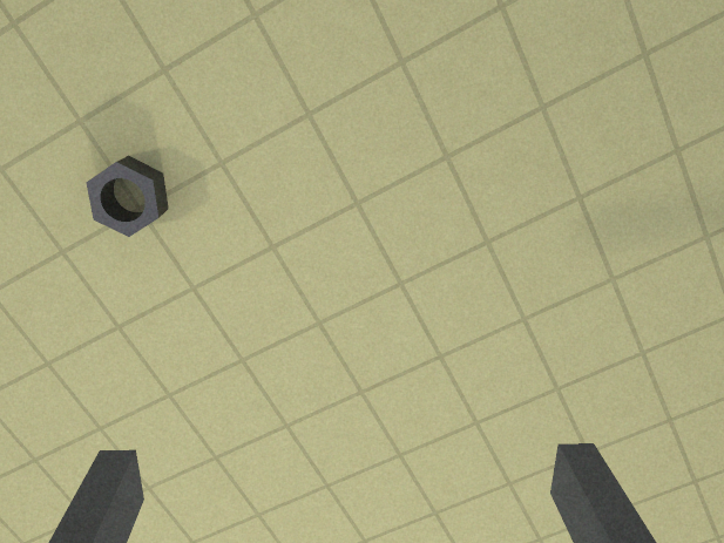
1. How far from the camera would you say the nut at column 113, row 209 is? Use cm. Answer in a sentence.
The nut at column 113, row 209 has a depth from the camera of 17.4 cm.
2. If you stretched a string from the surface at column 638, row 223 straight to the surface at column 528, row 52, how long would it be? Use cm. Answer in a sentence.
The distance from the surface at column 638, row 223 to the surface at column 528, row 52 is 6.2 cm.
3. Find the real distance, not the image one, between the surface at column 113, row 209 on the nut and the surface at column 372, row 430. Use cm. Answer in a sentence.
Between the surface at column 113, row 209 on the nut and the surface at column 372, row 430, the distance is 11.4 cm.
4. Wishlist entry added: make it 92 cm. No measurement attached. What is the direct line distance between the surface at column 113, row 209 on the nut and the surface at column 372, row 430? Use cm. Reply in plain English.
Straight-line distance, the surface at column 113, row 209 on the nut to the surface at column 372, row 430: 11.4 cm.
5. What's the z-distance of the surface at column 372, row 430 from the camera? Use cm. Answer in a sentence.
Along the camera's viewing axis, the surface at column 372, row 430 is 21 cm out.
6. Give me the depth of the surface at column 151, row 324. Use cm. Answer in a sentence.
Measured from the camera, the surface at column 151, row 324 is 19.4 cm away.
